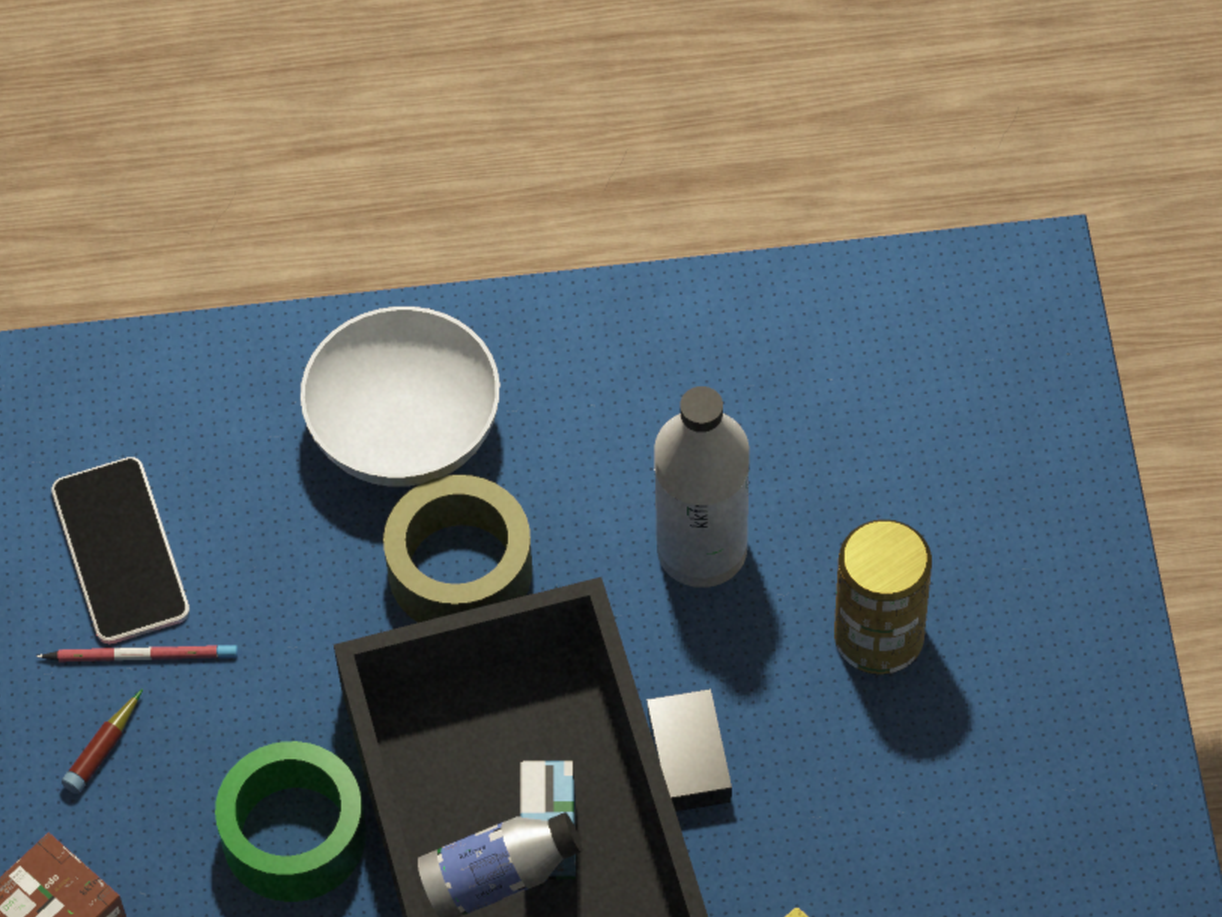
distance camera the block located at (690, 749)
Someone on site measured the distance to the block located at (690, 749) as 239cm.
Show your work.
Depth = 239.0 cm (from the question)
Answer: 239.0 cm
